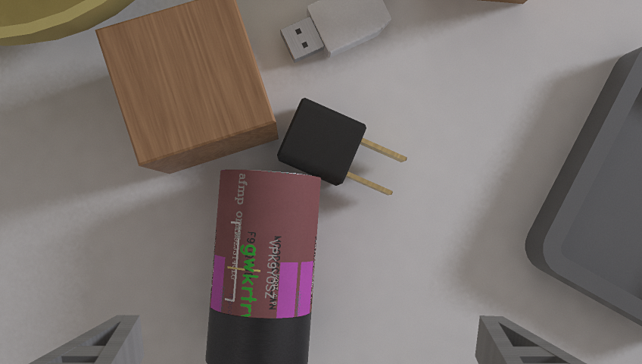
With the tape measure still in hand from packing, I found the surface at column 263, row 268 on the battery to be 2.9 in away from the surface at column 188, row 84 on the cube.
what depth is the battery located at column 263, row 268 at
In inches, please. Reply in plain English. The camera is 8 in from the battery located at column 263, row 268.
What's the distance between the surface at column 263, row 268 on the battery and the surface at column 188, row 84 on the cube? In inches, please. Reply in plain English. I'll go with the given 2.9 in.
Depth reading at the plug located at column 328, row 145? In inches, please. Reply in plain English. 8.9 in from the camera.
